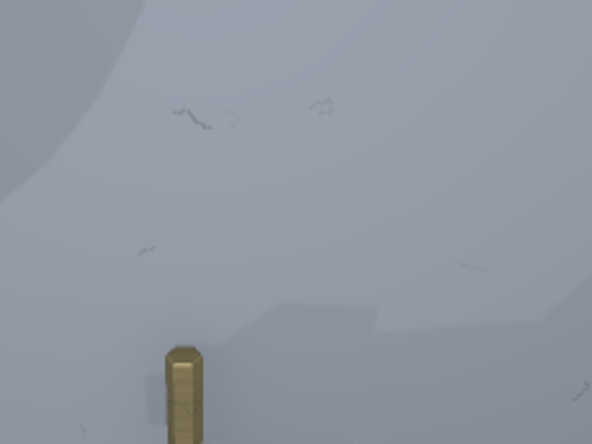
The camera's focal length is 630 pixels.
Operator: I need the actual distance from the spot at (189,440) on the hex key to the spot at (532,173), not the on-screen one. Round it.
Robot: 0.09 meters
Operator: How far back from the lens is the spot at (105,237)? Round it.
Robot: 0.12 meters
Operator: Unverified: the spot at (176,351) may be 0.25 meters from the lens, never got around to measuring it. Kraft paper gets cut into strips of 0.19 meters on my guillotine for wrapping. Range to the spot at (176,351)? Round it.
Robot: 0.13 meters
